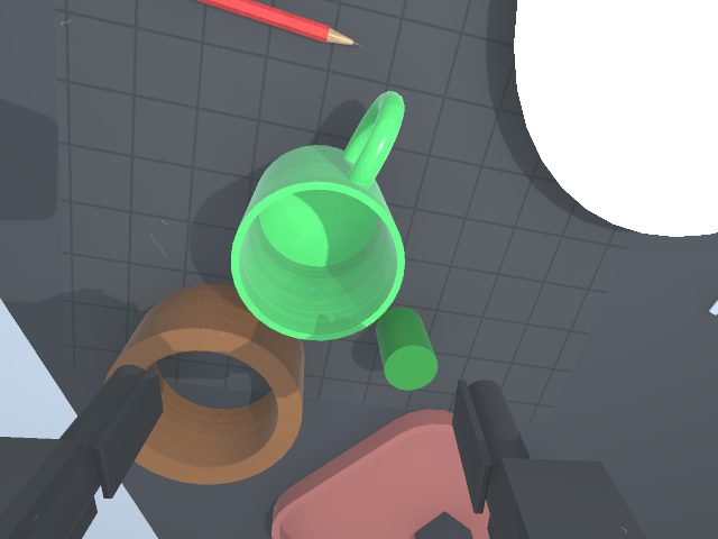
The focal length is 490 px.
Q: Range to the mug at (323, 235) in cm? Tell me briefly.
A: The camera is separated from the mug at (323, 235) by 26 cm.
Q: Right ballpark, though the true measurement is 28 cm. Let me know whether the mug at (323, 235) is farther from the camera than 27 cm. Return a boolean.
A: true
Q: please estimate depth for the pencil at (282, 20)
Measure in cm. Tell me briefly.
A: The camera sees the pencil at (282, 20) at a depth of 23 cm.
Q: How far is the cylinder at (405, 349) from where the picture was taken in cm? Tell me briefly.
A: In camera coordinates, the cylinder at (405, 349) has a depth of 27 cm.
